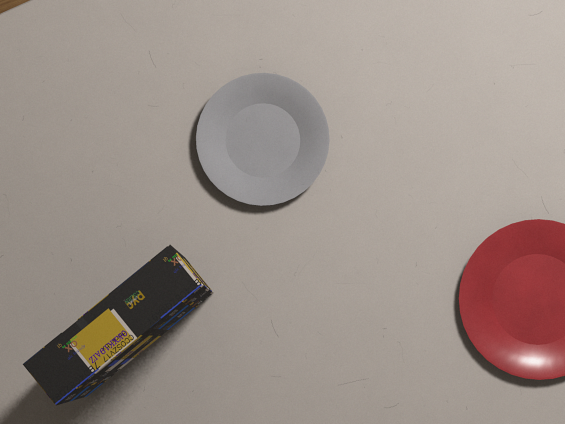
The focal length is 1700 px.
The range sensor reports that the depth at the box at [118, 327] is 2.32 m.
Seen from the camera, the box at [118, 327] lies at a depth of 2.32 m.
